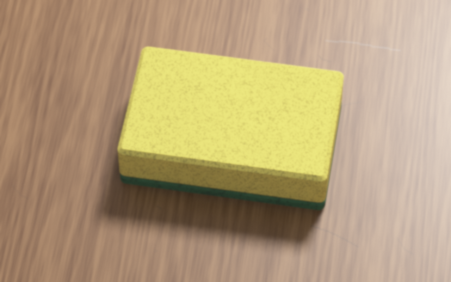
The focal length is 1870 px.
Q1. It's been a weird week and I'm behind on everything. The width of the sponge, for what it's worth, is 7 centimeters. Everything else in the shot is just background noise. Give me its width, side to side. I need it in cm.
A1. 7 centimeters.

